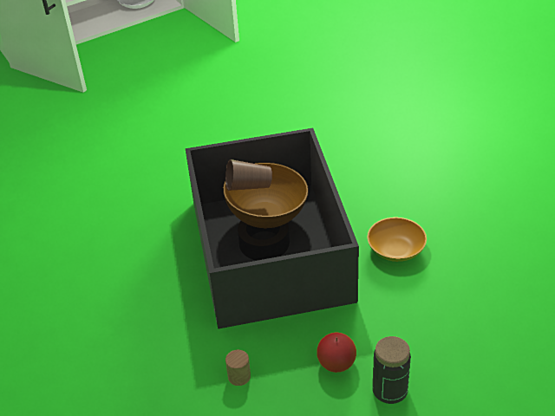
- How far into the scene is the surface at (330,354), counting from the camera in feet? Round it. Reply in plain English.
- About 5 feet from the camera.
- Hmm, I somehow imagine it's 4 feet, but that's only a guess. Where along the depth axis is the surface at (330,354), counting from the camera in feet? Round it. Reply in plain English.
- Roughly 5 feet from the viewpoint.
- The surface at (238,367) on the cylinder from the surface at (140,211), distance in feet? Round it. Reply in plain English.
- Roughly 2 feet.
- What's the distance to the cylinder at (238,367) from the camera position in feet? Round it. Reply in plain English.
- 5 feet.
